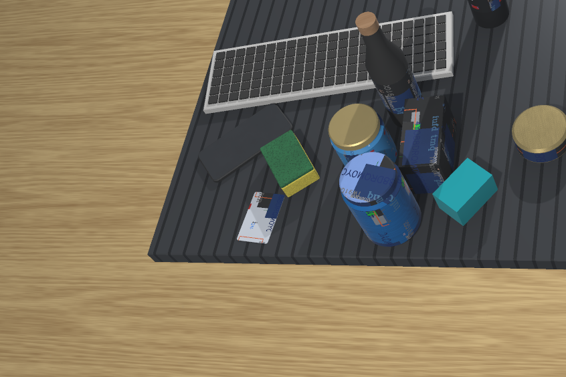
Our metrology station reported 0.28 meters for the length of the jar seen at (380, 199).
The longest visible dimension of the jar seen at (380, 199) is 0.28 meters.
